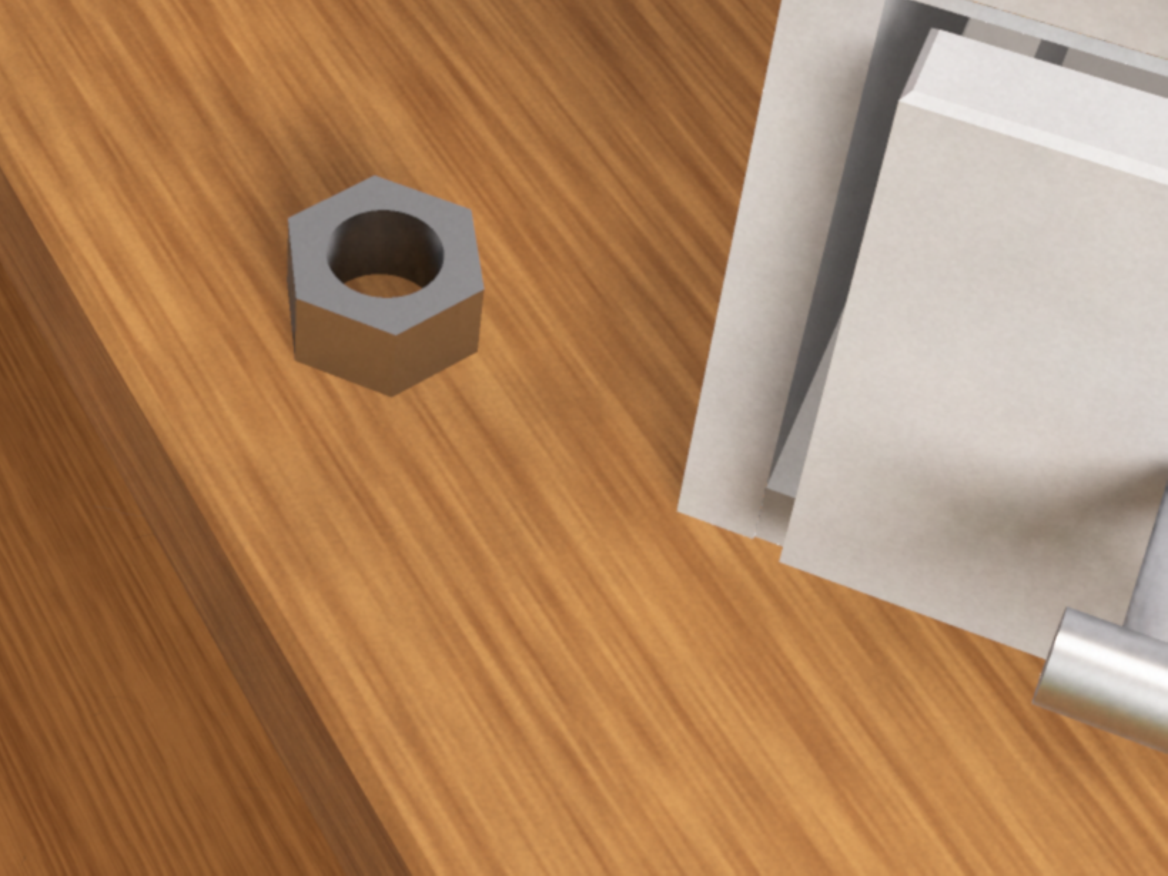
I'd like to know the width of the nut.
2.7 centimetres.

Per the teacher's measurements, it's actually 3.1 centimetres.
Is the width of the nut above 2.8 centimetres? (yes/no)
Yes.

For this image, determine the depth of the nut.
44.3 centimetres.

